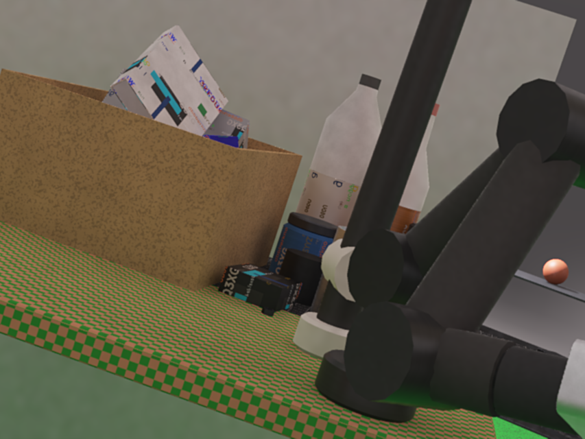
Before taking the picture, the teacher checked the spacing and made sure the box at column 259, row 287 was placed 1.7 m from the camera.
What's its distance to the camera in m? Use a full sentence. The depth at the box at column 259, row 287 is 1.7 m.
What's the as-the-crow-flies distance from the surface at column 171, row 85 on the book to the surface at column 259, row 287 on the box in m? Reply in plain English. Straight-line distance, the surface at column 171, row 85 on the book to the surface at column 259, row 287 on the box: 0.39 m.
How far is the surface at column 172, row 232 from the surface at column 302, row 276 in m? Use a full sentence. The distance from the surface at column 172, row 232 to the surface at column 302, row 276 is 0.27 m.
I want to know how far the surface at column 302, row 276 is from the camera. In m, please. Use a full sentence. The depth at the surface at column 302, row 276 is 1.84 m.
